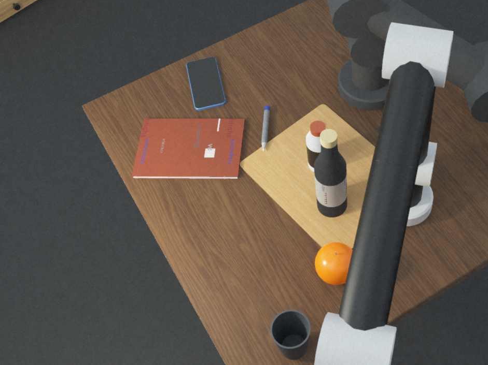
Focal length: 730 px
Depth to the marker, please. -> Around 1.56 m
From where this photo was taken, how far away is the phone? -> Around 1.65 m
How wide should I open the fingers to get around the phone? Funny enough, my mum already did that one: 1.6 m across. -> 1.6 m can't be right. It looks like about 0.07 m.
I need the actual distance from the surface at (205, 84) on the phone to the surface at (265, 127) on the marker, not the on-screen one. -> Around 0.19 m
